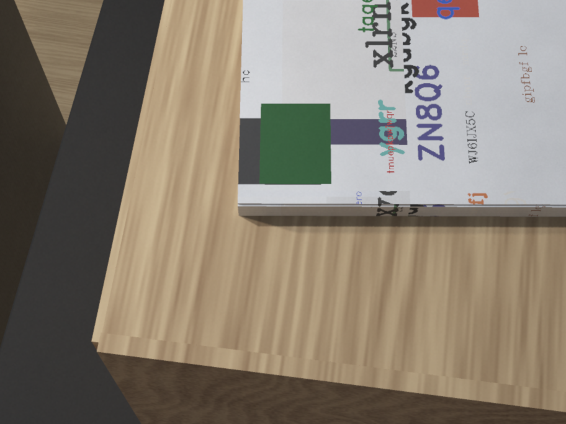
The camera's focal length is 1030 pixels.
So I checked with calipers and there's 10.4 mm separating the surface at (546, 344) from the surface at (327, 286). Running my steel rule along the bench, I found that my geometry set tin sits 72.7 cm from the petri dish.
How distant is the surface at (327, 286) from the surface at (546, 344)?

About 10.4 cm, going by the photo. Is 10.4 mm a typo?

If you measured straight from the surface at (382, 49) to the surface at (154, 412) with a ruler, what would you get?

They're about 23.7 cm apart.

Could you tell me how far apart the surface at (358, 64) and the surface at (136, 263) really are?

14.9 cm or so.

